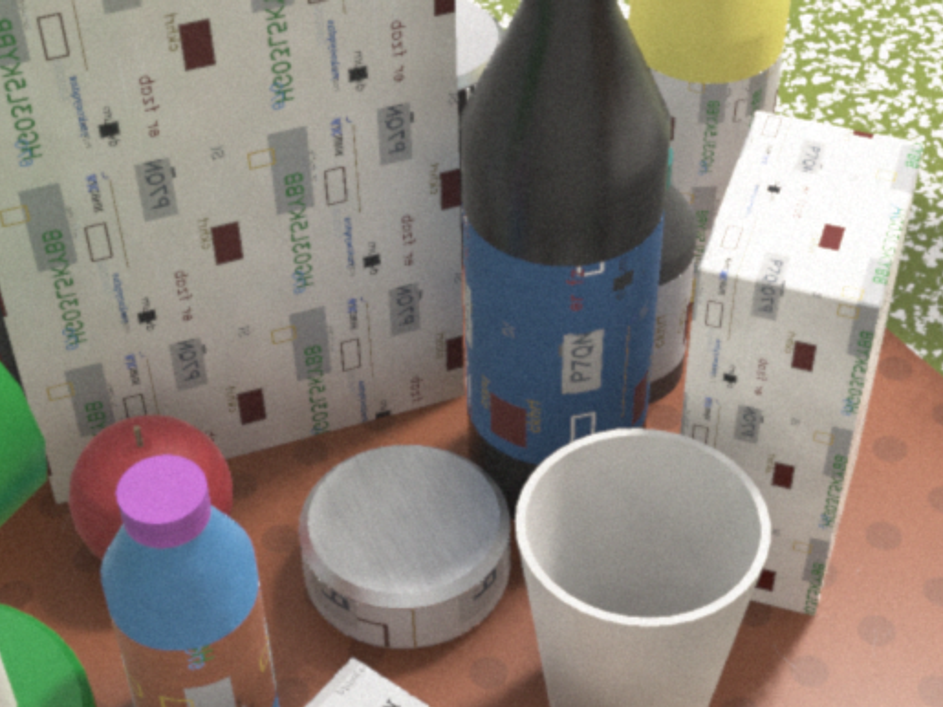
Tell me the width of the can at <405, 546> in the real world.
The width across the can at <405, 546> works out to 82 millimeters.
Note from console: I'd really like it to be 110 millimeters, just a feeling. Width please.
The can at <405, 546> measures 82 millimeters across.
